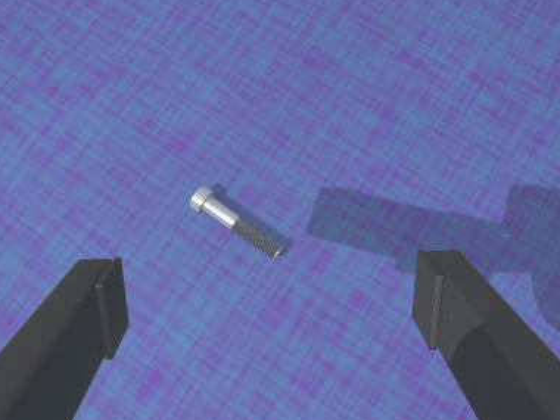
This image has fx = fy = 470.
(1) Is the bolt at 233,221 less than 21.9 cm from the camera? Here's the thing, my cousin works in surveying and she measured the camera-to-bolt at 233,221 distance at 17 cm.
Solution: yes
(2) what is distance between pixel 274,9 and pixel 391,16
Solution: The segment joining pixel 274,9 and pixel 391,16 has a length of 4.9 cm.
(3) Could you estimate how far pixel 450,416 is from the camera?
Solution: Relative to the camera, pixel 450,416 sits at a depth of 16.4 cm.
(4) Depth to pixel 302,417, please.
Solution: Relative to the camera, pixel 302,417 sits at a depth of 16.5 cm.
